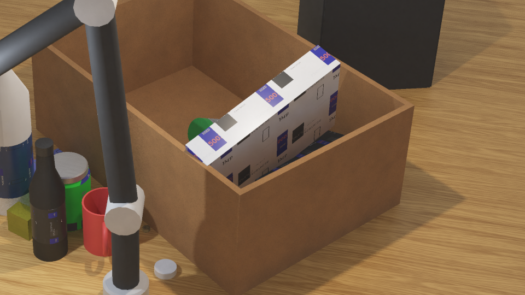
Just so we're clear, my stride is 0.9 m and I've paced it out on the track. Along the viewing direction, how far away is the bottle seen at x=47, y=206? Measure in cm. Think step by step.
Physical span ≈ 5.9 cm
Edge pixels: (29, 200), (65, 198)
Span in the image = sqrt((65 - 29)^2 + (200 - 198)^2) = 36 px
Focal length ≈ 1180 px
Depth = focal length * physical span / span in the image = 1180 * 5.9 / 36 = 193.4 cm
